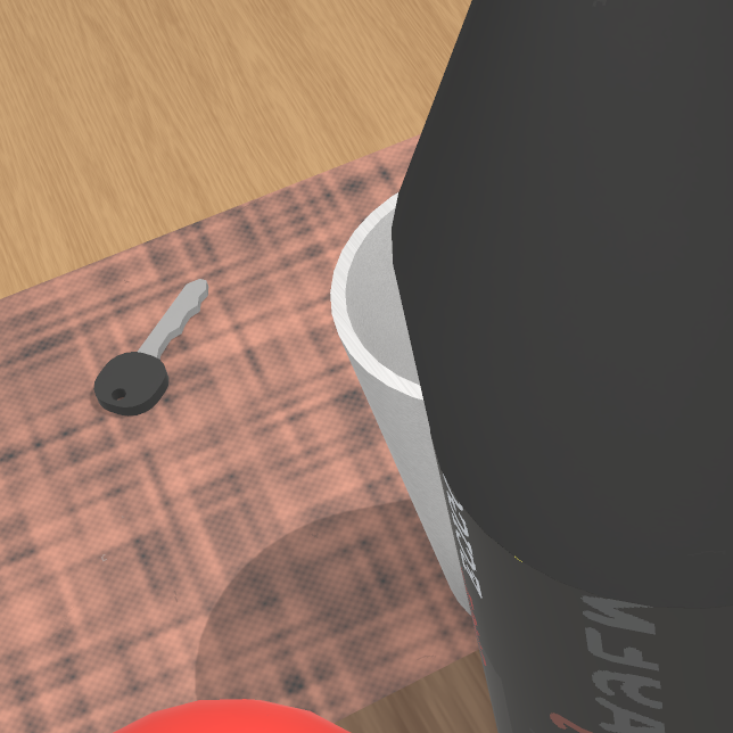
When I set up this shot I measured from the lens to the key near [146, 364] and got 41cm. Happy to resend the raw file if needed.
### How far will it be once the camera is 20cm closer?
21cm

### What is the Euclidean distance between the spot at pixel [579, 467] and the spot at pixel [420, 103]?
116.3cm

